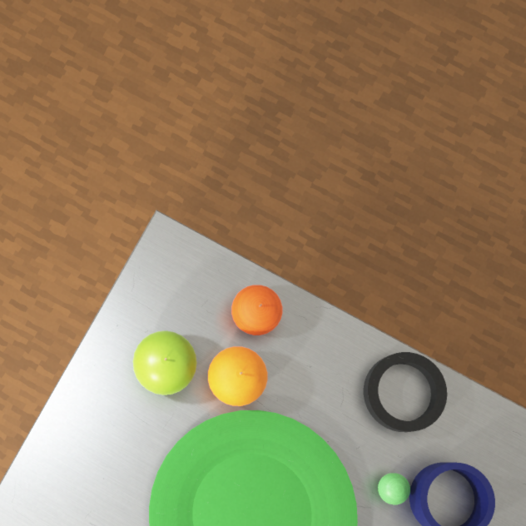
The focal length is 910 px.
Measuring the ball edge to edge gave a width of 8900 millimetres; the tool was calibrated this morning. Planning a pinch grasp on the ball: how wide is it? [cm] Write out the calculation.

8900 millimetres can't be right, so I'll go by the picture.
Distance ≈ 114.6 cm
Edges: (378, 488), (409, 488)
Apparent size = 409 − 378 = 31 px
True size = distance × apparent size ÷ focal length = 114.6 × 31 ÷ 910 = 3.9 cm
